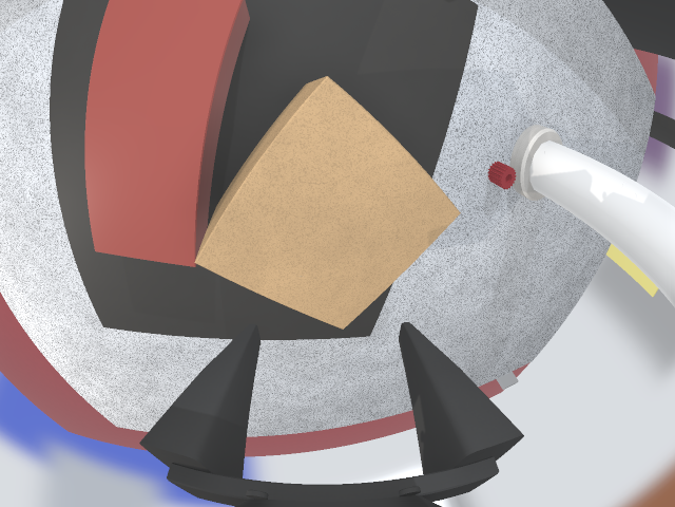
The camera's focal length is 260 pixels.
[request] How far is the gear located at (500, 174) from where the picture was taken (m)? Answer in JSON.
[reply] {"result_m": 0.219}
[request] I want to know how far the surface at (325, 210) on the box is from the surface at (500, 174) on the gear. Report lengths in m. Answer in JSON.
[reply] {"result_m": 0.196}
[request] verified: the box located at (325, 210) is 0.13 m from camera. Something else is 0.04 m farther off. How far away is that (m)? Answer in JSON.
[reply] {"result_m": 0.17}
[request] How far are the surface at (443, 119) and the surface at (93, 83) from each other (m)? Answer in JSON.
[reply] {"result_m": 0.255}
